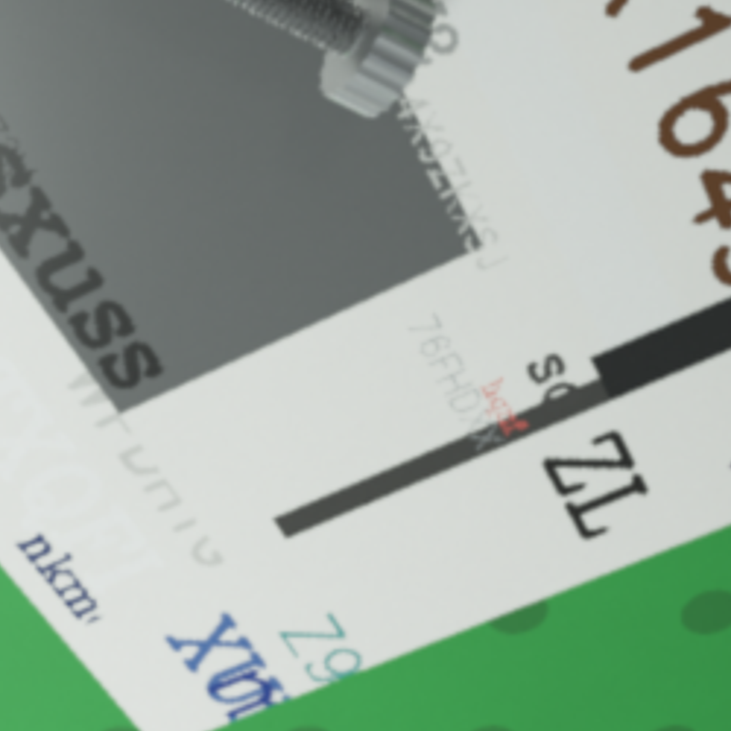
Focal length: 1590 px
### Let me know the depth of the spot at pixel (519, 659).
486 millimeters

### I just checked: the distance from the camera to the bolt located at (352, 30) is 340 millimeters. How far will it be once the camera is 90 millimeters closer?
250 millimeters

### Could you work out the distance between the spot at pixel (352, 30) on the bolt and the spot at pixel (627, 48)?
70 millimeters

